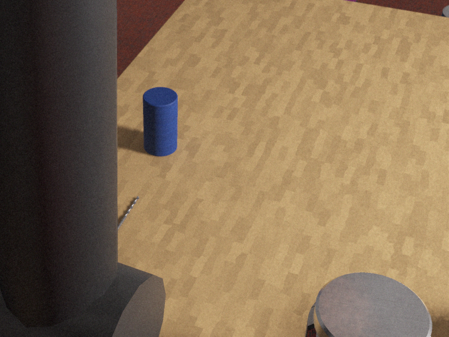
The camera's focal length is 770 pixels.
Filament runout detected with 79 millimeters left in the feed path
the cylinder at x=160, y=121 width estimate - 35 millimeters
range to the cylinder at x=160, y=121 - 800 millimeters
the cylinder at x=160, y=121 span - 75 millimeters
